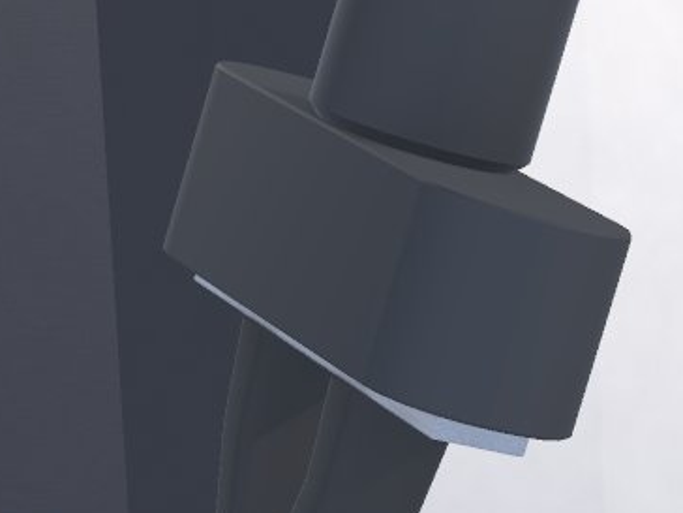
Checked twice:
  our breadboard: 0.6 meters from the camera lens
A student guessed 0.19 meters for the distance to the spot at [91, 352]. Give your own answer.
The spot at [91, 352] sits 3.95 meters from the camera.
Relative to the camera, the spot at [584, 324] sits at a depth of 0.98 meters.
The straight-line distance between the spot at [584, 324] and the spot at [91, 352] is 2.98 meters.
